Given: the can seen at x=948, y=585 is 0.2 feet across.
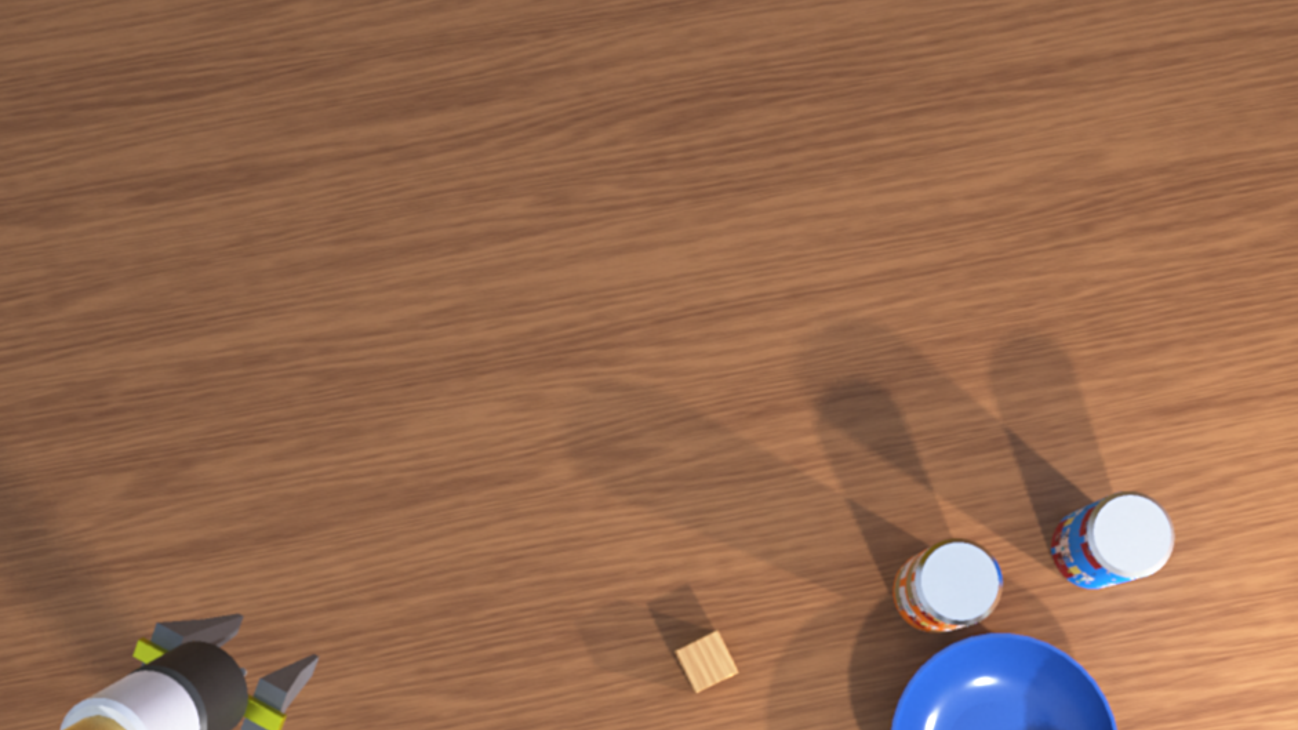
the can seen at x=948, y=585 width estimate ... 0.2 feet
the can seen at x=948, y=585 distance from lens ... 3.8 feet
